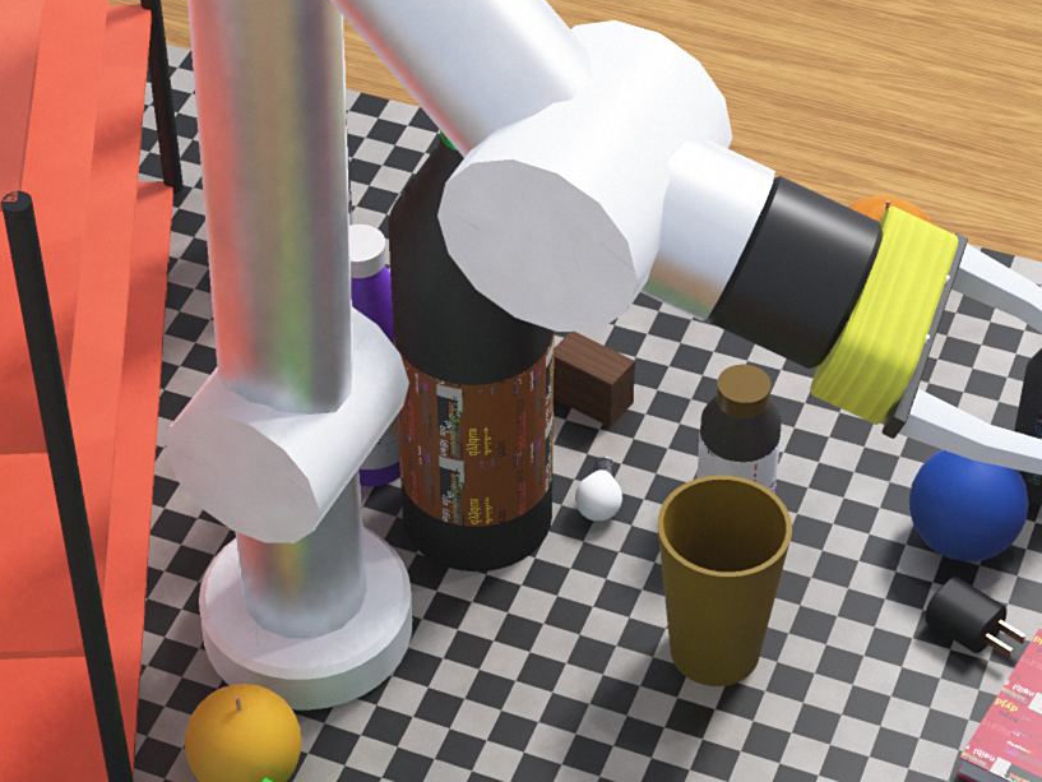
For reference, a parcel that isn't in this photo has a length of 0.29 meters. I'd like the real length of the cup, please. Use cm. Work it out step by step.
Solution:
Depth: about 147.7 cm
Edge pixels: (725, 476), (725, 685)
Span in pixels = 685 - 476 = 209 px
Focal length: about 2710 px
Real span = depth * span in pixels / focal length = 147.7 * 209 / 2710 = 11.4 cm
